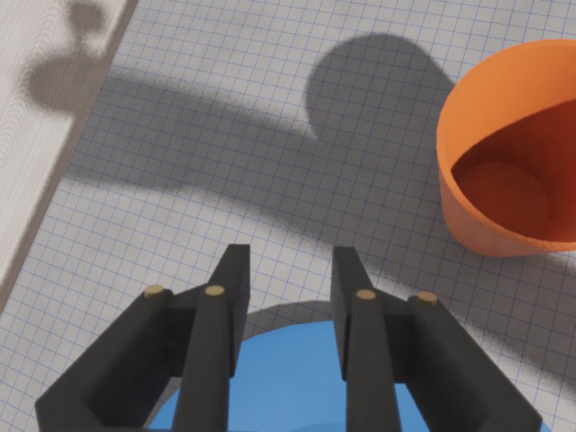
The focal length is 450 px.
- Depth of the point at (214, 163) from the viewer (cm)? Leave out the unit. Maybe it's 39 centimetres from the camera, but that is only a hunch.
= 31.9
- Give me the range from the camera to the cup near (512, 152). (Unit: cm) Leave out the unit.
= 25.9
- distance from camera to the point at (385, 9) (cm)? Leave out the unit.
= 31.8
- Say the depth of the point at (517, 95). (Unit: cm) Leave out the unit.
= 21.2
